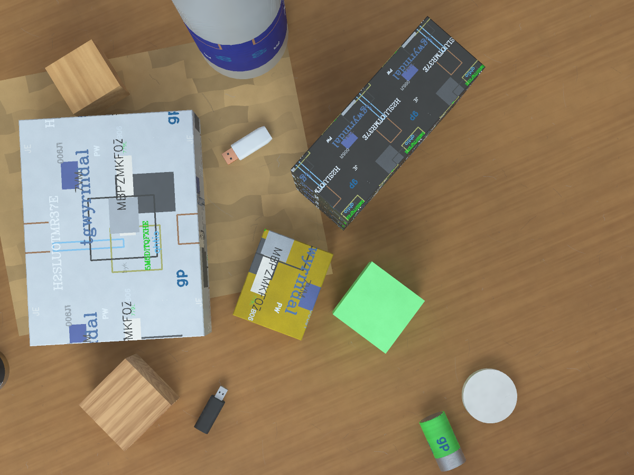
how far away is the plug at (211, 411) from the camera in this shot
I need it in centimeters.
I'd say 100 centimeters.

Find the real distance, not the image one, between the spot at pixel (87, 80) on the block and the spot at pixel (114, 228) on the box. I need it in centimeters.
My estimate is 14 centimeters.

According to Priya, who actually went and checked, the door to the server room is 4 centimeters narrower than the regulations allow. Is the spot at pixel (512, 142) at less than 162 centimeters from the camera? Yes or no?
Yes.

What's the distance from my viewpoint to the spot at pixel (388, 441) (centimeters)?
The camera is 101 centimeters from the spot at pixel (388, 441).

